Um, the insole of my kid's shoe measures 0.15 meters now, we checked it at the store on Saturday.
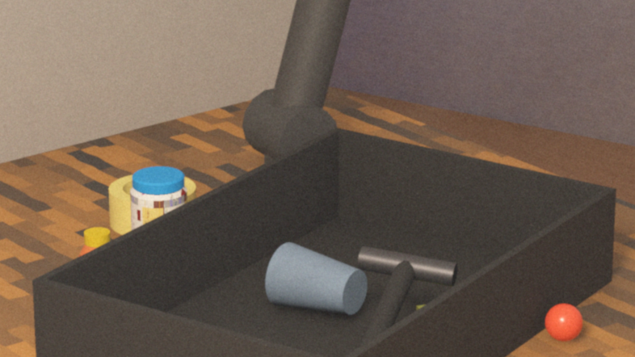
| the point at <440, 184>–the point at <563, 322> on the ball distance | 0.34 meters |
